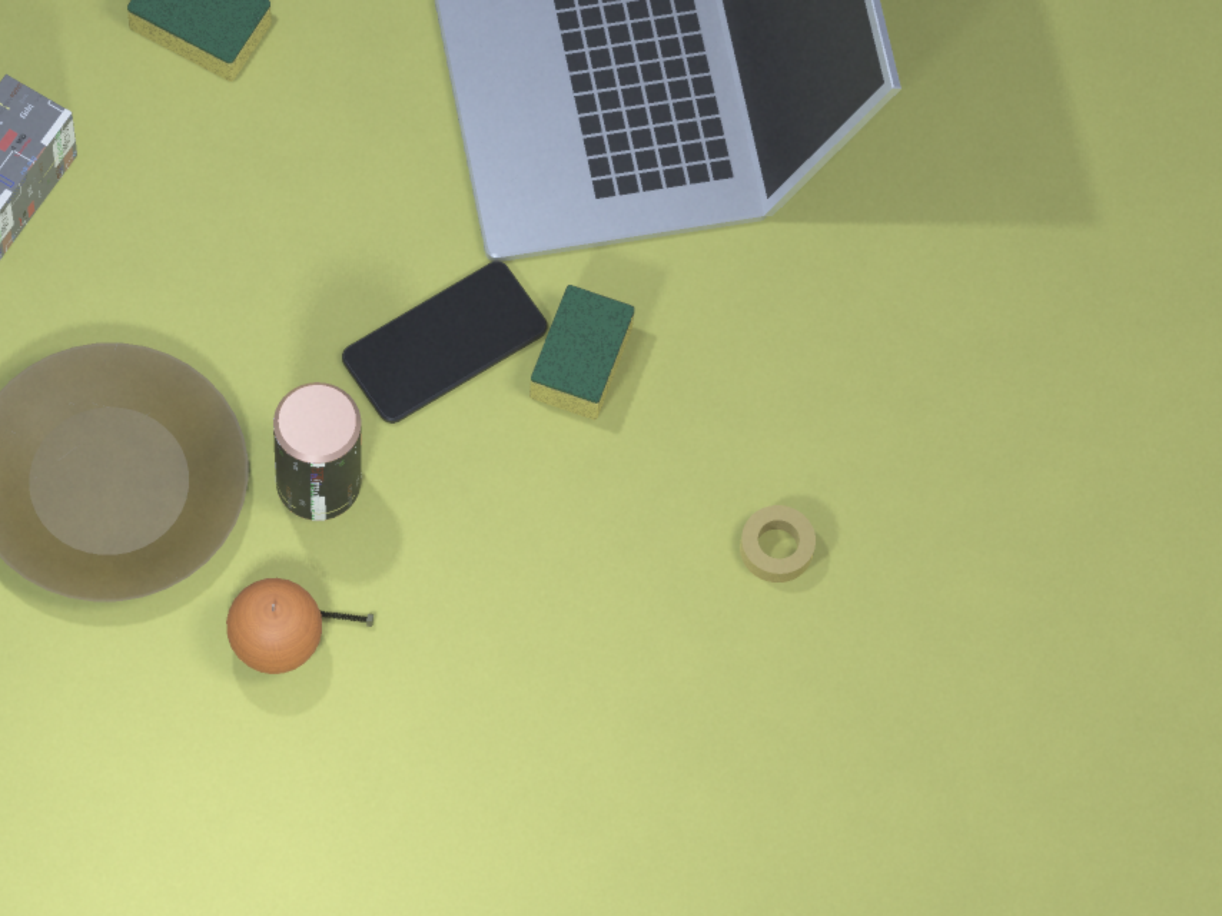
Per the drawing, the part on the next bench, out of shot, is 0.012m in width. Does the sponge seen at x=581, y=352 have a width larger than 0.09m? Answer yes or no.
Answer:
No
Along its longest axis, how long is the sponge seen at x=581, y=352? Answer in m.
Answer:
0.09m
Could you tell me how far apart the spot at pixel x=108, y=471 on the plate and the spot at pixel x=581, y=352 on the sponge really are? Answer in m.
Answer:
0.38m
